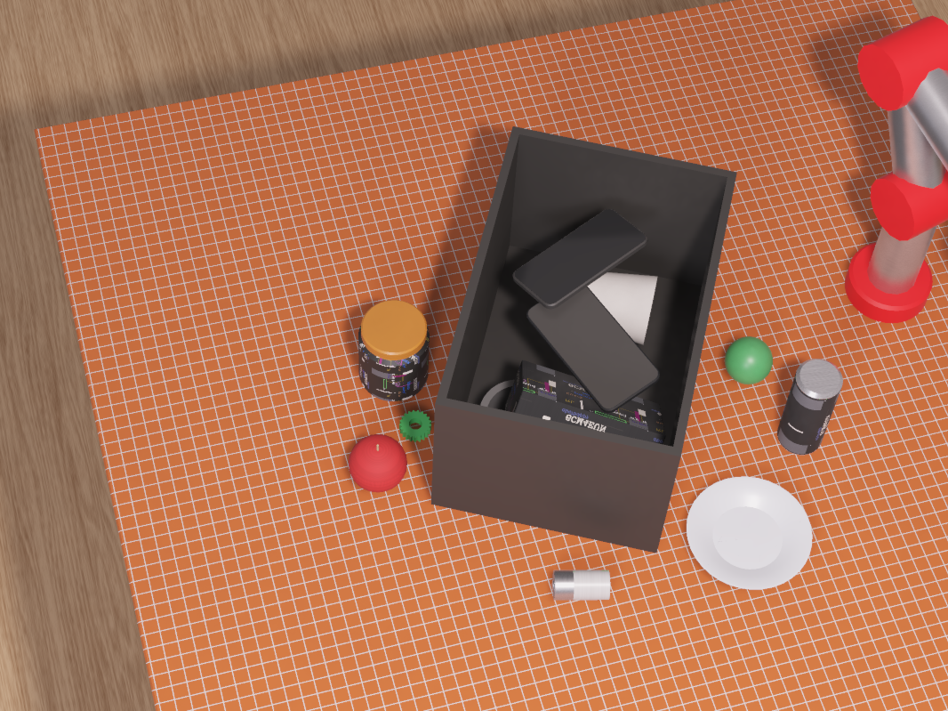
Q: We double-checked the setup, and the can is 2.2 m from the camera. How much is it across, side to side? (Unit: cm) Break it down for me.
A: Depth = 220.0 cm (as stated)
Edge pixels: (787, 399), (831, 414)
Size in the image = sqrt((831 - 787)^2 + (414 - 399)^2) = 46 px
Focal length ≈ 2000 px
Physical size = depth * size in the image / focal length = 220.0 * 46 / 2000 = 5.1 cm
